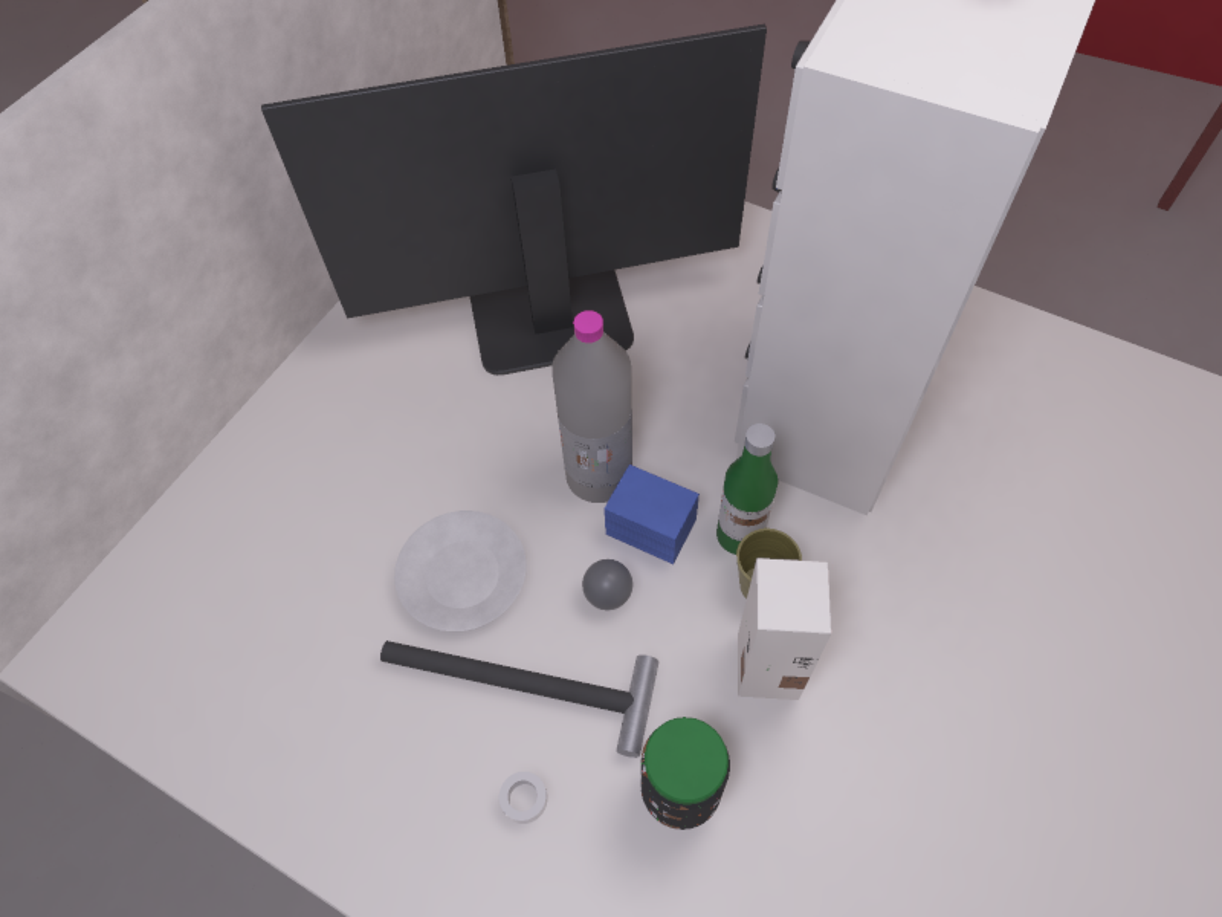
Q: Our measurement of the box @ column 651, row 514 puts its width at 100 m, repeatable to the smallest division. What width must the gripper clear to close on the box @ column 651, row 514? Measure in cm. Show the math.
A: 100 m can't be right, so I'll go by the picture.
Depth ≈ 113.1 cm
Edges: (611, 495), (690, 530)
Span in pixels = √((690 - 611)² + (530 - 495)²) = 86 px
Focal length ≈ 940 px
True span = depth · span in pixels / focal length = 113.1 · 86 / 940 = 10.3 cm
